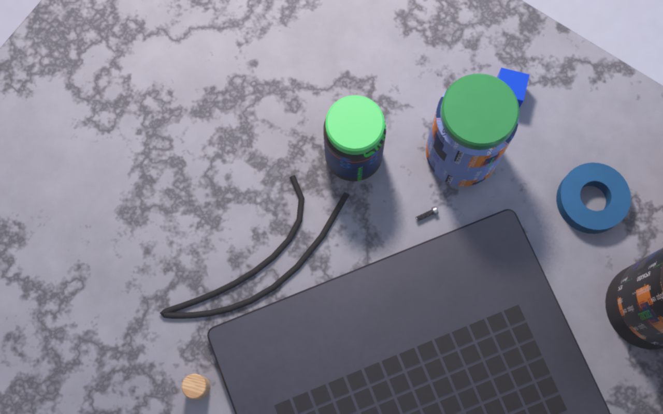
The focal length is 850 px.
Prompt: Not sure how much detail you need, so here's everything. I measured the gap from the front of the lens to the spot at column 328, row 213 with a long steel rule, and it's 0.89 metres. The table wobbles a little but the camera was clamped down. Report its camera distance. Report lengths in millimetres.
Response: 890 mm

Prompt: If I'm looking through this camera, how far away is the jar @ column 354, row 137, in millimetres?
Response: roughly 803 mm

